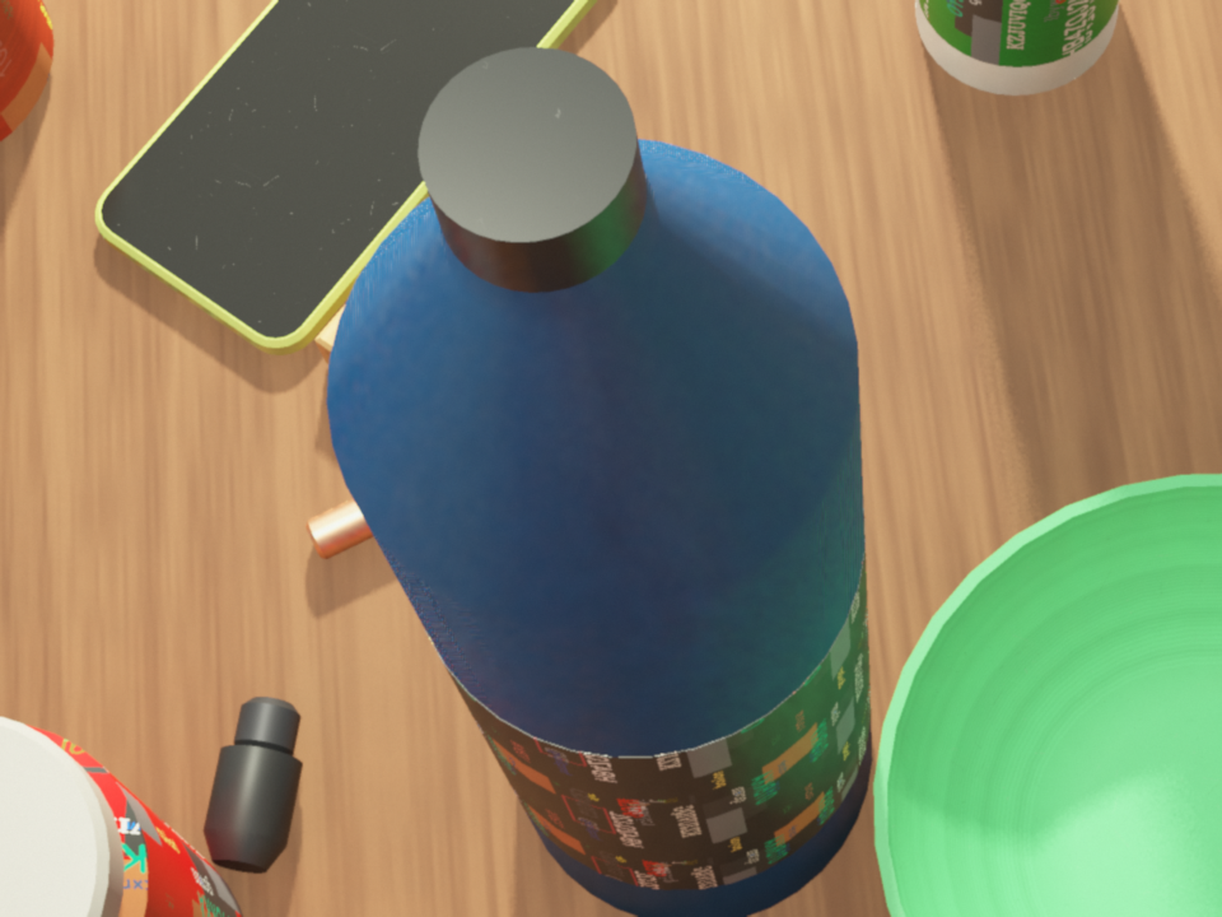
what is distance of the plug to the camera 62.5 centimeters
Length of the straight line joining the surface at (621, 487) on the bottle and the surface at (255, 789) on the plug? 26.3 centimeters
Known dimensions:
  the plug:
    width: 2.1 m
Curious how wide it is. 2.1 m can't be right. It looks like about 2.1 centimeters.
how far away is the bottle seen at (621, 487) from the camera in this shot 38.9 centimeters
